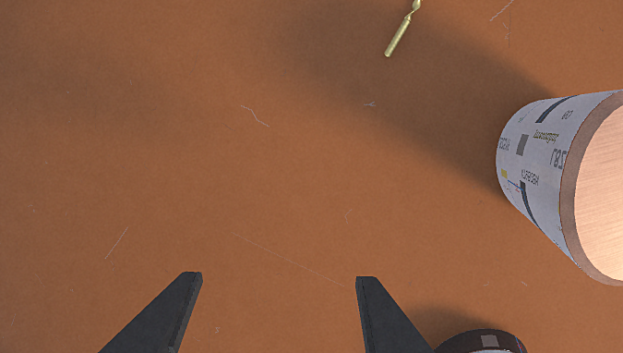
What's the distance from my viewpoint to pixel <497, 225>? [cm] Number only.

20.6

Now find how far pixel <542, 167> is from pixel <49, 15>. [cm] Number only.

44.7

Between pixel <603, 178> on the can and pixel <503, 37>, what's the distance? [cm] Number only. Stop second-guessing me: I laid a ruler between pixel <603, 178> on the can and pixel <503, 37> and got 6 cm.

6

